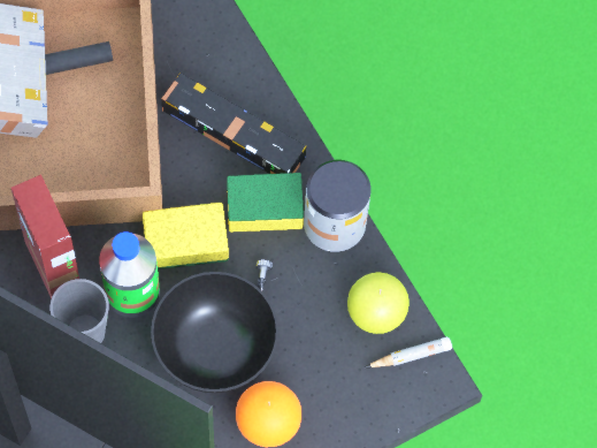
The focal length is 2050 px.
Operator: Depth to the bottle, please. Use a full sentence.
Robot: Seen from the camera, the bottle lies at a depth of 2.33 m.
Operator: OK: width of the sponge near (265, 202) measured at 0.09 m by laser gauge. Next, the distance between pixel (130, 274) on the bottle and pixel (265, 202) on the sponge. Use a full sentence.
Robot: The direct distance between pixel (130, 274) on the bottle and pixel (265, 202) on the sponge works out to 0.22 m.
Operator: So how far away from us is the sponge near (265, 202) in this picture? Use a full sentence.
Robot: The z-distance from the camera to the sponge near (265, 202) is 2.52 m.
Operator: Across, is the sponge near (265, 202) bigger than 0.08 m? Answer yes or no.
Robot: Yes
